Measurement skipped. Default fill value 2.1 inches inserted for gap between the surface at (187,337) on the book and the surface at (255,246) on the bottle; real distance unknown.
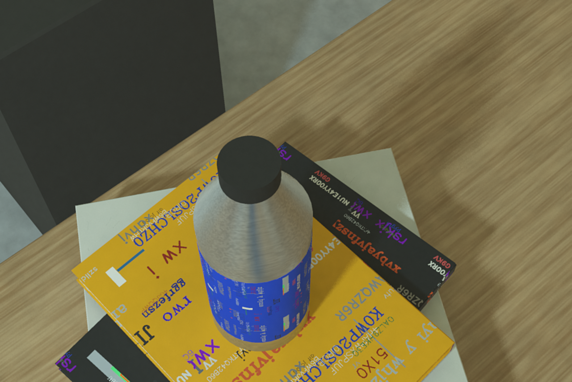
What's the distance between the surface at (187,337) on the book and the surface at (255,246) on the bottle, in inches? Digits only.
5.3
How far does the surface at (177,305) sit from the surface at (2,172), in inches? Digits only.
41.9
